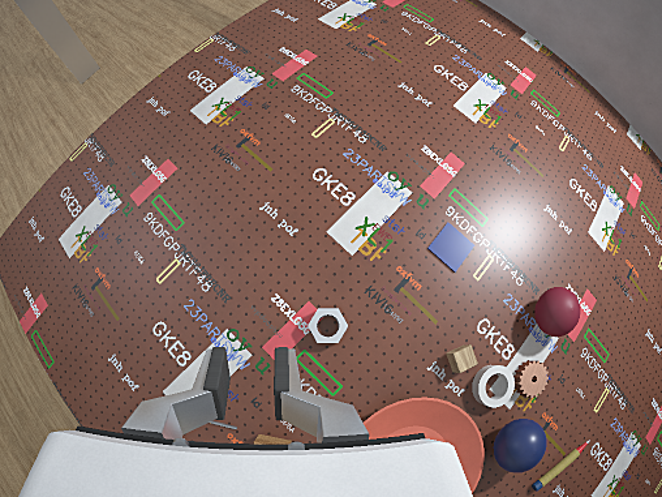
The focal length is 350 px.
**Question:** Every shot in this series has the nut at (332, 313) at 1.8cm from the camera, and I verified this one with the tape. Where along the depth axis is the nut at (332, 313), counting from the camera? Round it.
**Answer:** I think there's been a mix-up: it looks like 38cm, not 1.8cm.

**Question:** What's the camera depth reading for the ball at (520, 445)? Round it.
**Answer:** 31cm

